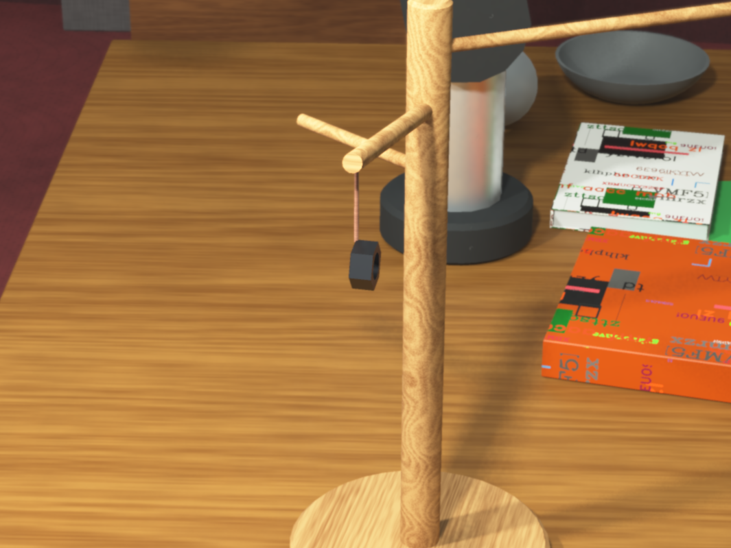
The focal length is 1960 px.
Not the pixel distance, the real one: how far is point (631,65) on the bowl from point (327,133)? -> That's roughly 82.2 centimetres.
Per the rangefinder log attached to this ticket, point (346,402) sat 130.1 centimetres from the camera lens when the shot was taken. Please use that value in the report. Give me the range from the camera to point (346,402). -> The camera is 130.1 centimetres from point (346,402).
